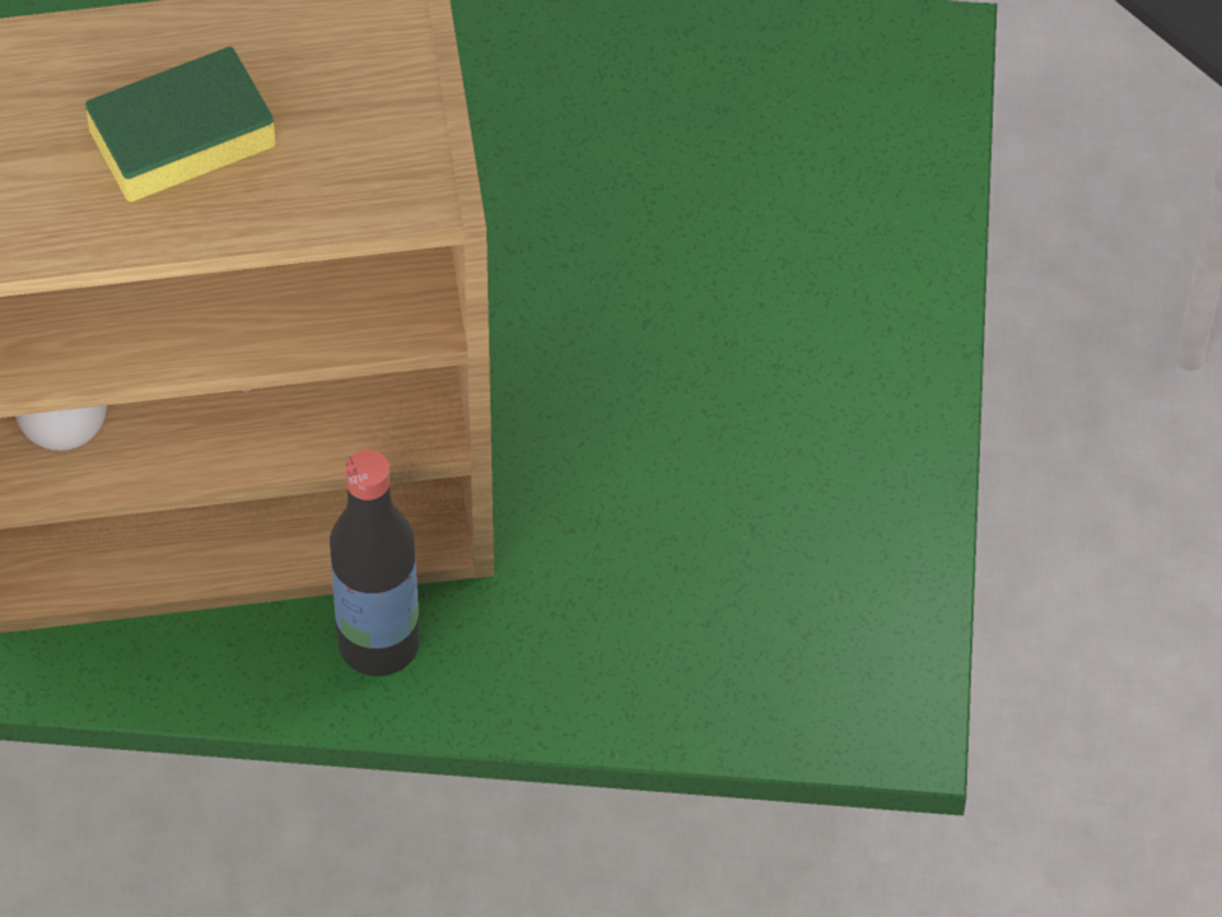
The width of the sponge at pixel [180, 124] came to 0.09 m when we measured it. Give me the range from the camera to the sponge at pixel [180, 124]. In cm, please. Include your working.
Real span = 9.0 cm (your figure)
Edges: (161, 73), (200, 174)
Span in the image = √((200 − 161)² + (174 − 73)²) = 108 px
Focal length ≈ 4280 px
Distance from the camera = focal length × real span / span in the image = 4280 × 9.0 / 108 = 356.7 cm
